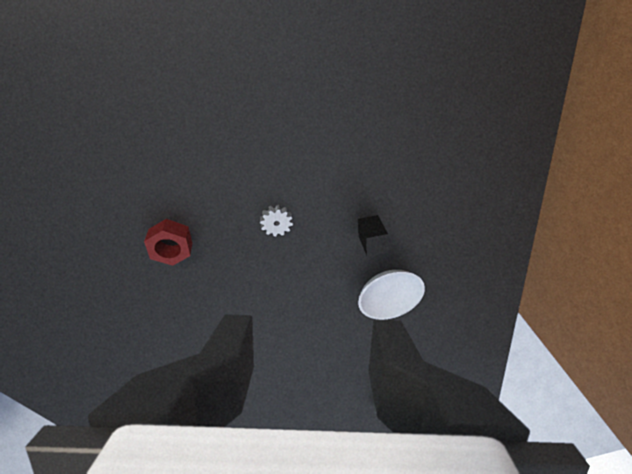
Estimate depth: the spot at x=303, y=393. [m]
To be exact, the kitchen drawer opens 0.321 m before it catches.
roughly 0.591 m
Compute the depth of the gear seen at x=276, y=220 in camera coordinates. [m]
roughly 0.357 m
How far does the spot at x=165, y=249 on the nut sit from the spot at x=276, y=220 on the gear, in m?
roughly 0.117 m
